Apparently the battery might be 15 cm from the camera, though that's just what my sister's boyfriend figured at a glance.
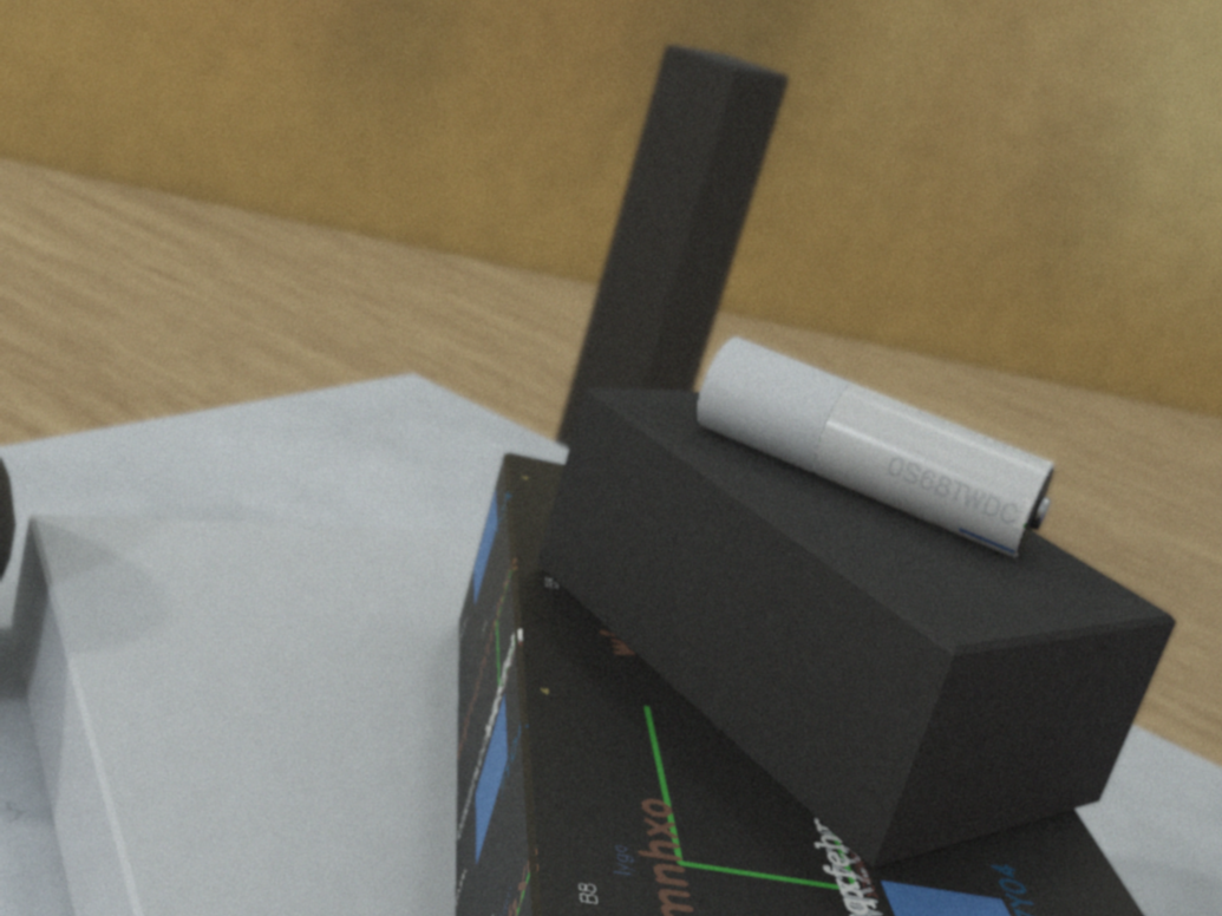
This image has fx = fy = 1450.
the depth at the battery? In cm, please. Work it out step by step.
Physical size ≈ 1.4 cm
Edges: (857, 490), (894, 400)
Apparent size = sqrt((894 - 857)^2 + (490 - 400)^2) = 97 px
Distance = focal length * physical size / apparent size = 1450 * 1.4 / 97 = 20.9 cm
